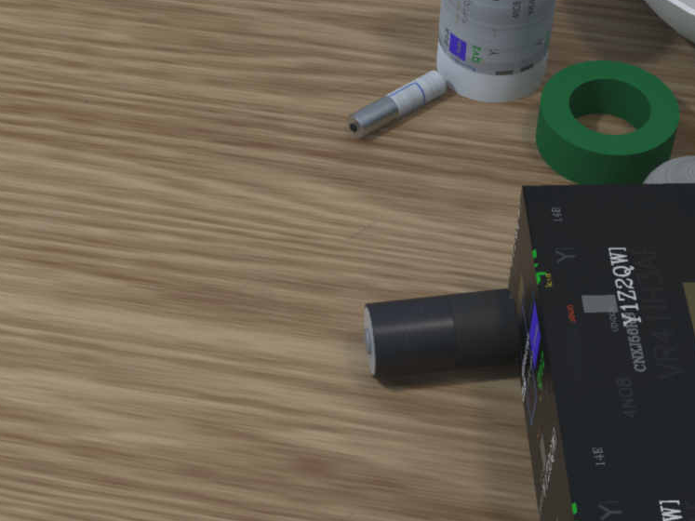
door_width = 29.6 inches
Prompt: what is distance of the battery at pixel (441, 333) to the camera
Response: I'd estimate 20.2 inches.

